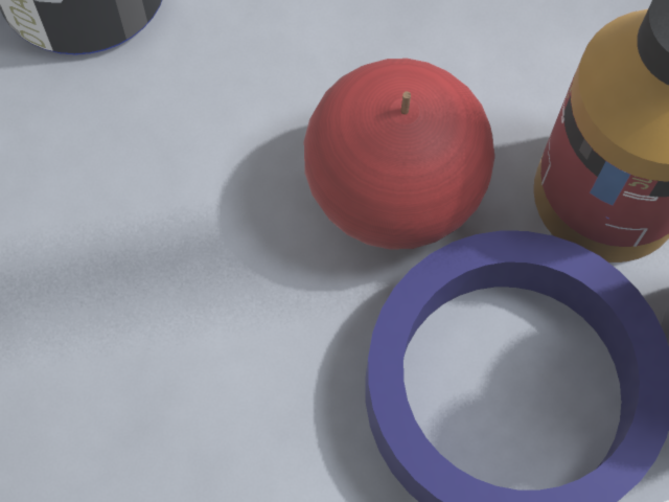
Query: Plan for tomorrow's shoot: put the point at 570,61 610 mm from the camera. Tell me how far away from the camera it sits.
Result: Approximately 440 mm
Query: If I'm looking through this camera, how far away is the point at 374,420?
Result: Approximately 368 mm
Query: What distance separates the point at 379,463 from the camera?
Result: Approximately 381 mm
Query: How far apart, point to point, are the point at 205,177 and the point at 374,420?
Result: Approximately 114 mm
